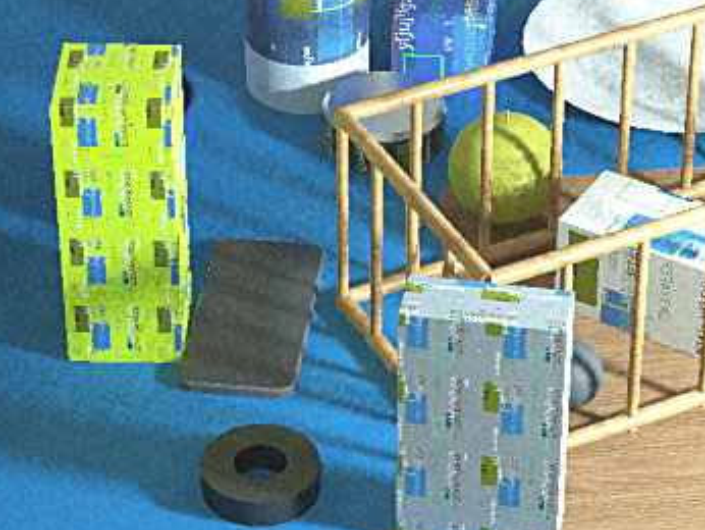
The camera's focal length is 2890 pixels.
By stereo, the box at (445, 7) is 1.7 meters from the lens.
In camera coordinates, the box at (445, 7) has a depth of 1.7 meters.
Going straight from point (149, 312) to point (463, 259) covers 0.2 meters.
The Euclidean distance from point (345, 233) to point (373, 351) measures 0.06 meters.
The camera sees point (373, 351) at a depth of 1.53 meters.
